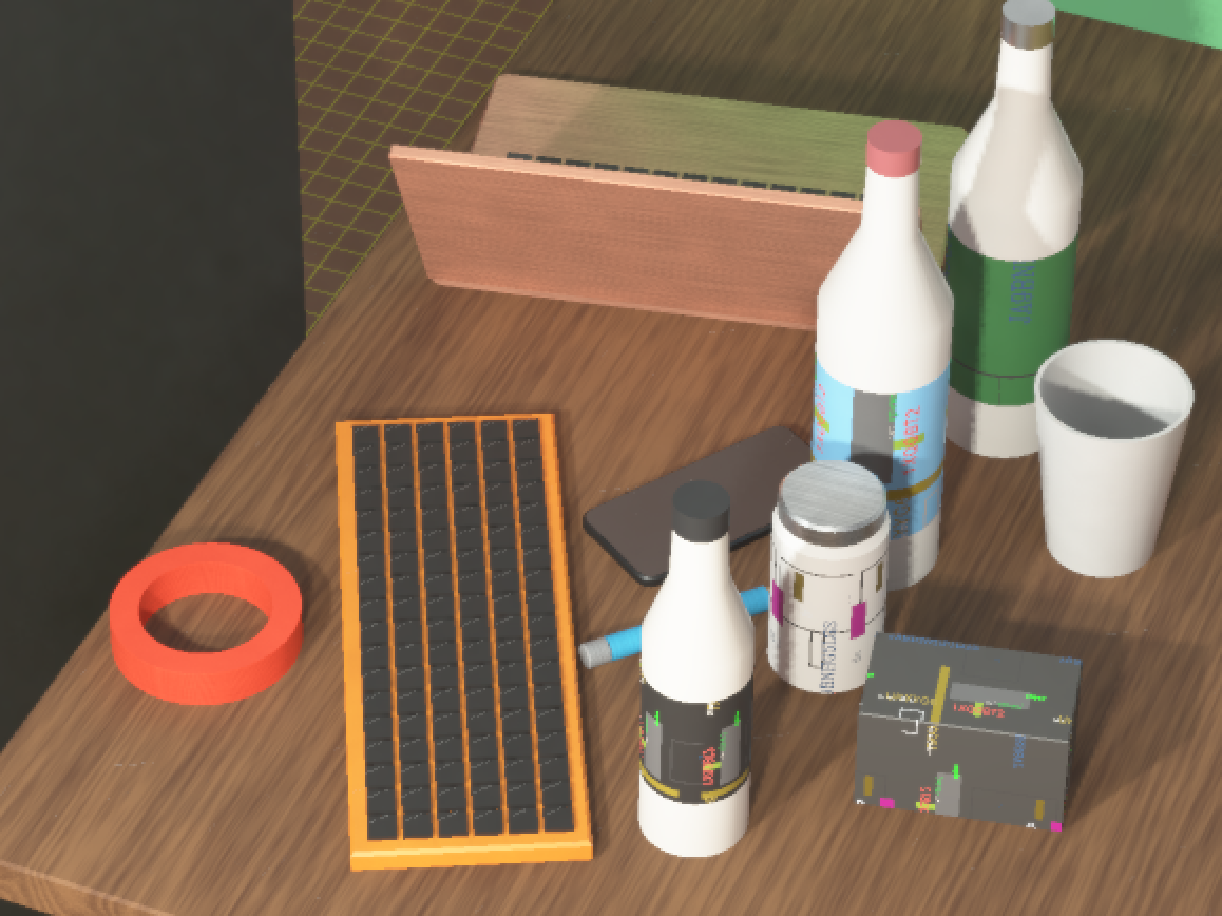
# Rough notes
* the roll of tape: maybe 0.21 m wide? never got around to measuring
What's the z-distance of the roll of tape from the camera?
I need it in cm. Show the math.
True span ≈ 10.7 cm
Opposite edges: (110, 623), (300, 623)
Span in pixels = 300 - 110 = 190 px
Focal length ≈ 4790 px
Depth = focal length * true span / span in pixels = 4790 * 10.7 / 190 = 269.8 cm
